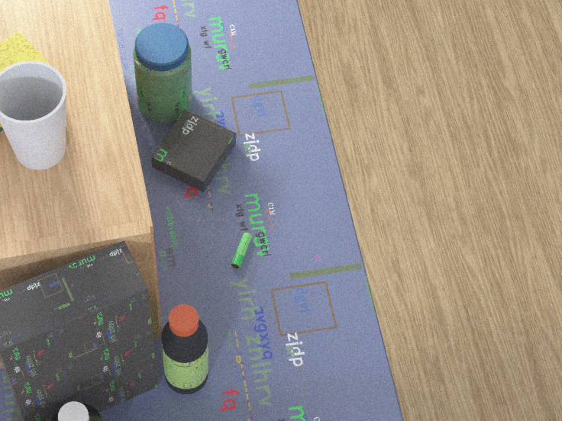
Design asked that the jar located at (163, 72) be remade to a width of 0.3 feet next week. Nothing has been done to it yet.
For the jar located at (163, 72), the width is 0.2 feet.
